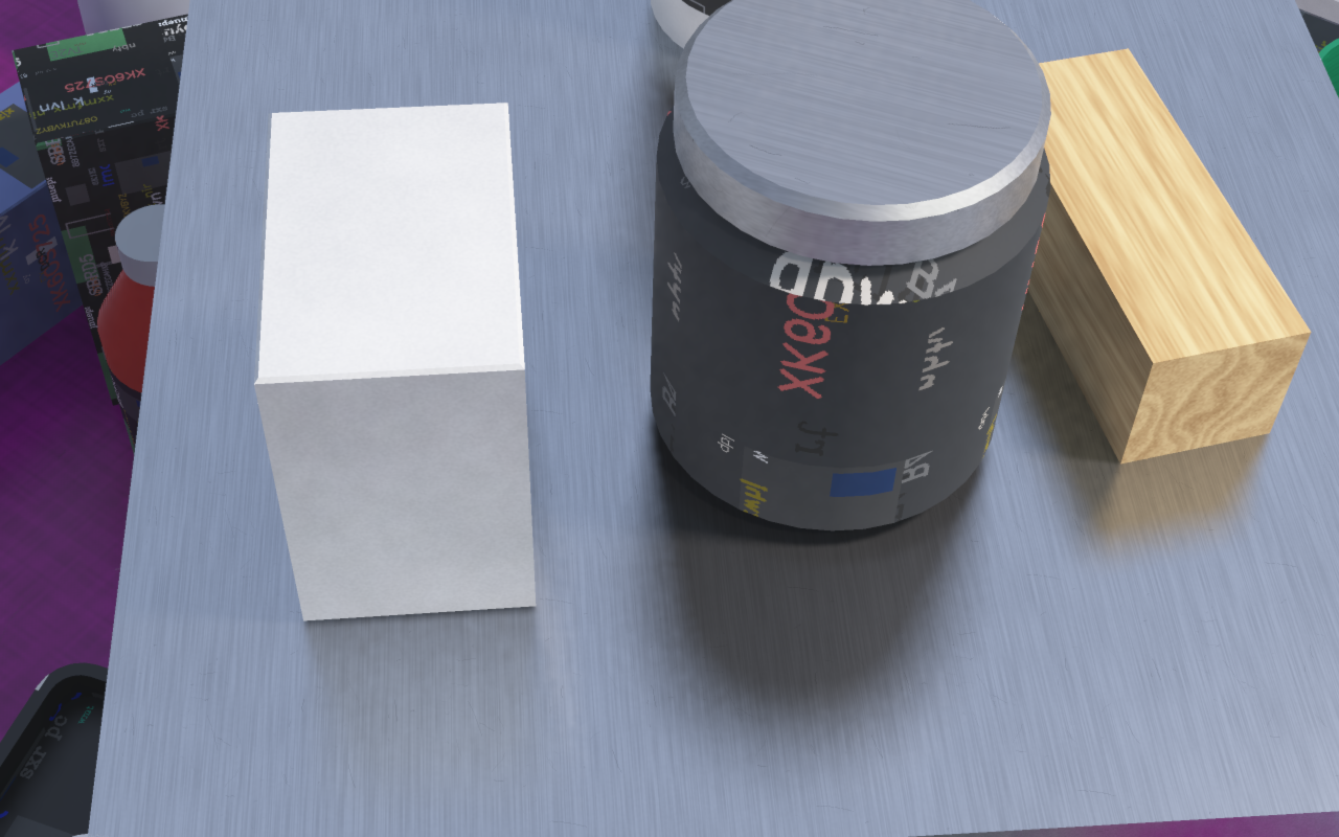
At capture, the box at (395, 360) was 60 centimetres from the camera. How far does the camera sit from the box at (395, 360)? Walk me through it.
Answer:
Depth = 60.0 cm (as stated)
So the depth is 60.0 cm.
